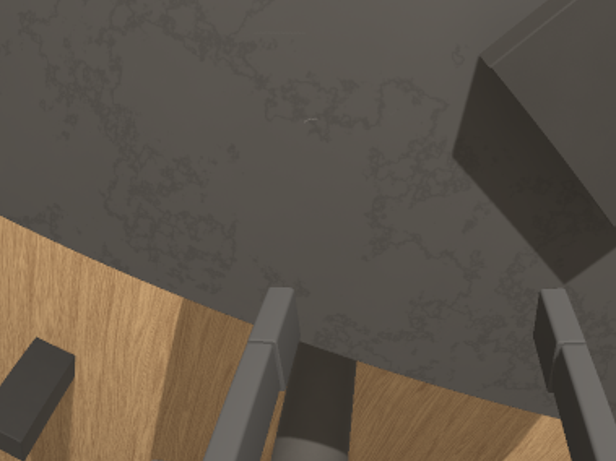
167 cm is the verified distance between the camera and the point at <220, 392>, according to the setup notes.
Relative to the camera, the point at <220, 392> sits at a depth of 167 cm.
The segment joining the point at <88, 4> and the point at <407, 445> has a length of 169 cm.
